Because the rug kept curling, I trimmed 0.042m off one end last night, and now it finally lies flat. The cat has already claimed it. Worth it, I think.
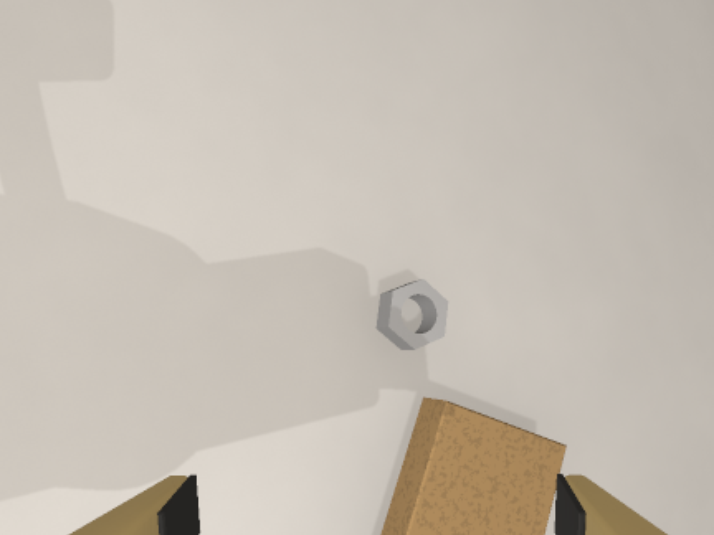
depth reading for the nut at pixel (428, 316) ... 0.234m
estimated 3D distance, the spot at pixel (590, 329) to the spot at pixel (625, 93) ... 0.134m
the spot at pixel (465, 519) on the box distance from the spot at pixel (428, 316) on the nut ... 0.083m
